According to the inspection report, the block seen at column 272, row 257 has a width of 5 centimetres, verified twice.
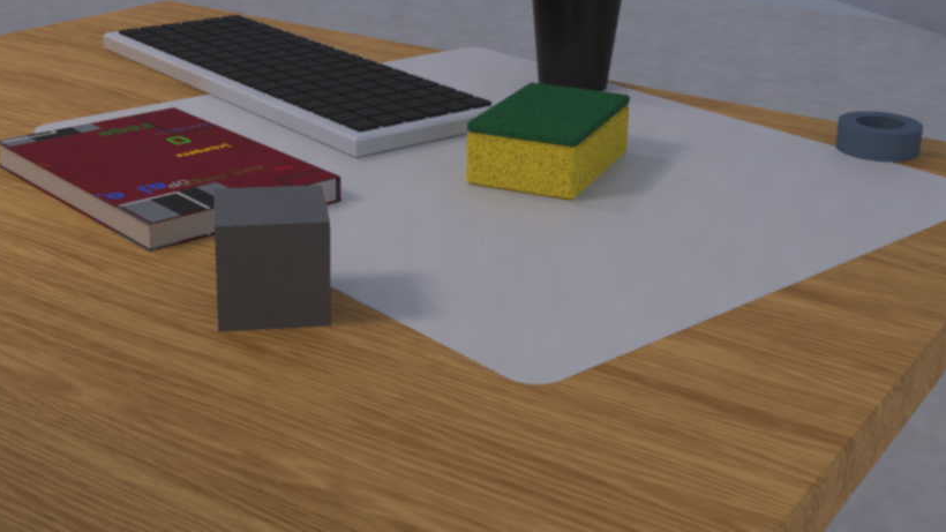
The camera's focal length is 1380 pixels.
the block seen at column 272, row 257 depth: 61.8 centimetres.
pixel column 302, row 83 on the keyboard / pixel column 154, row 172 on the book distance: 20.9 centimetres.
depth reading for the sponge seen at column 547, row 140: 79.8 centimetres.
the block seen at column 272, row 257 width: 5 centimetres.
